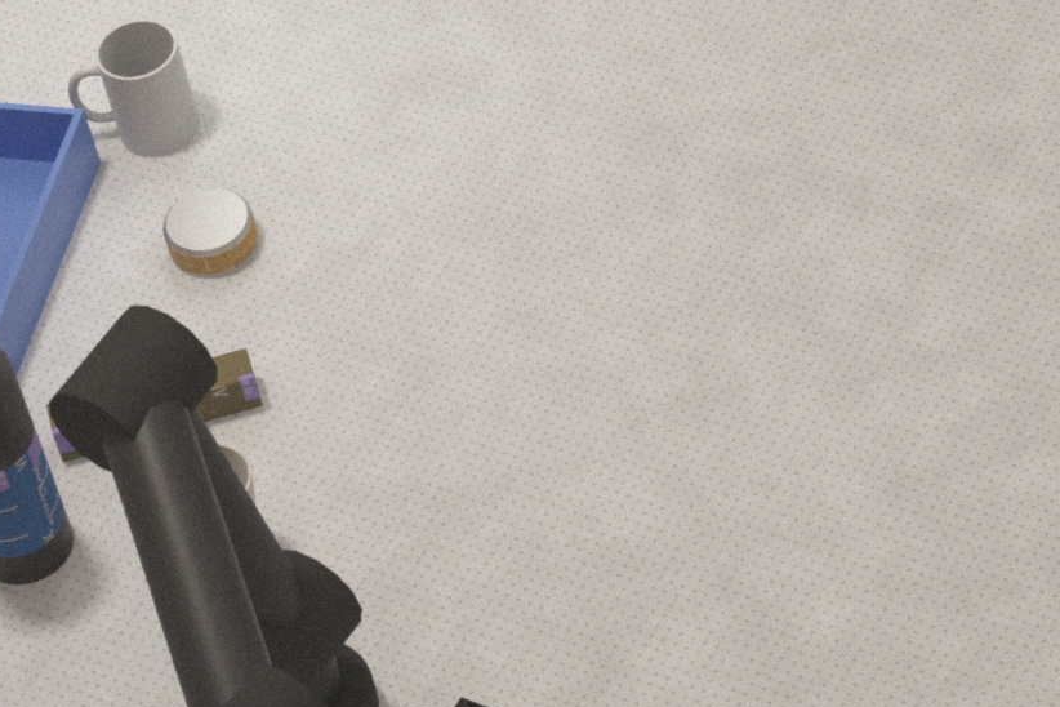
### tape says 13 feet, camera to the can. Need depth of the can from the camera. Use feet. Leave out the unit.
13

